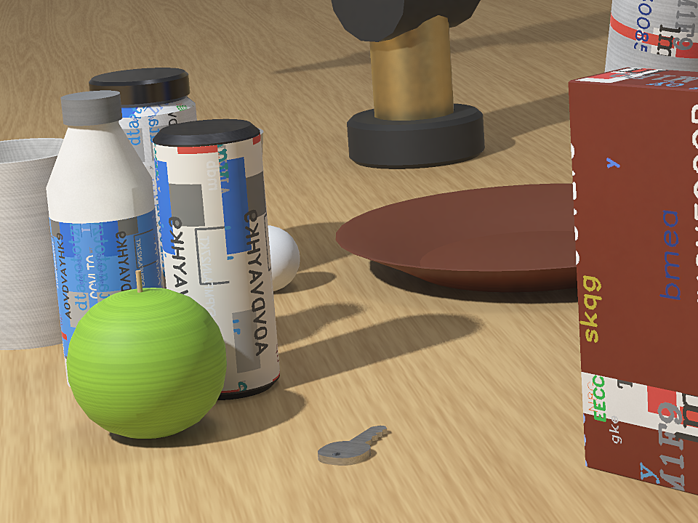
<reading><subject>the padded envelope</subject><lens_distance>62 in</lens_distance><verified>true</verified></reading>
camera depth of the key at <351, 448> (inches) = 35.1
